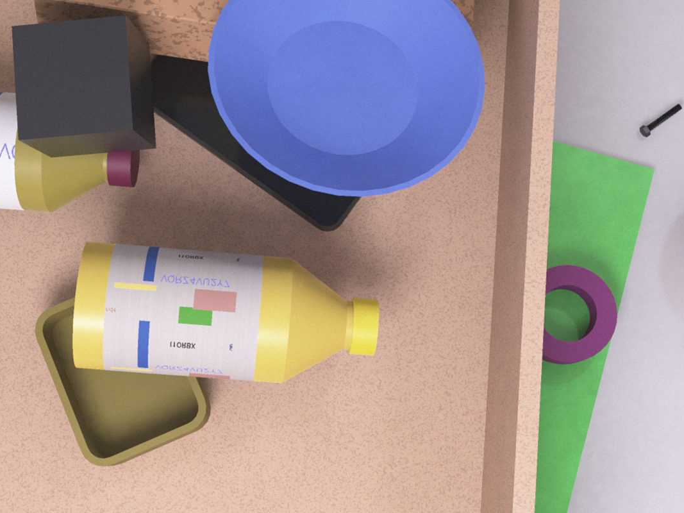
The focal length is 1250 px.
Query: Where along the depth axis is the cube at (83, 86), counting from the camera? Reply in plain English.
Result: Roughly 608 mm.
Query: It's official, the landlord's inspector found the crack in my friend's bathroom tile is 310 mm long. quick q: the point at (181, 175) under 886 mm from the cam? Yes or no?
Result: yes
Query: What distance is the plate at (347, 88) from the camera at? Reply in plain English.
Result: 640 mm, roughly.
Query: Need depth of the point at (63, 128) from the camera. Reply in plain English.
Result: The point at (63, 128) sits about 607 mm away.
